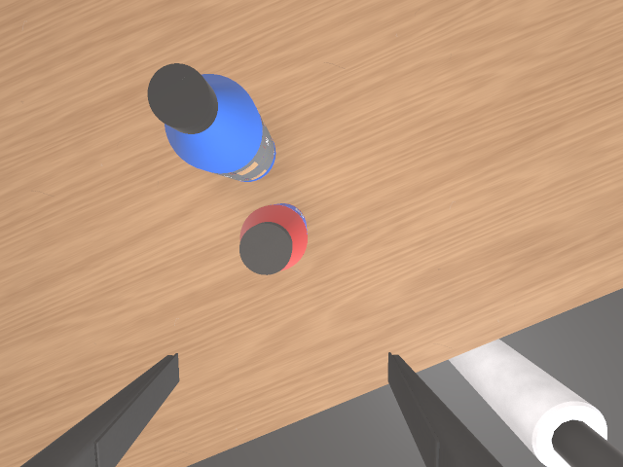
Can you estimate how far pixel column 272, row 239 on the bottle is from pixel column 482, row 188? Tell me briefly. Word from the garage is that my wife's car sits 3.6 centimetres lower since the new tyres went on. Around 26.2 centimetres.
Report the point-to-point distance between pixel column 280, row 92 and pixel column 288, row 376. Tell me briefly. About 31.4 centimetres apart.
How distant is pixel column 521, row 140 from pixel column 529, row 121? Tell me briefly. The distance is about 2.1 centimetres.
